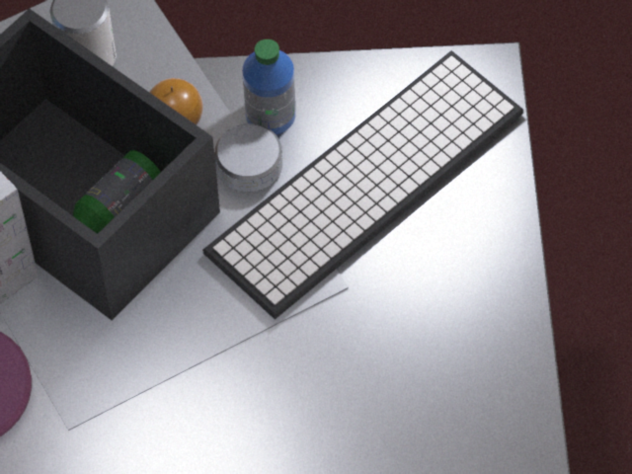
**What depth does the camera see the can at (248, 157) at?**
9.2 feet.

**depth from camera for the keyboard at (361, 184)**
9.2 feet.

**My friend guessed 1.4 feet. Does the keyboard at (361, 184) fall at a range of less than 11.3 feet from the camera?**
Yes.

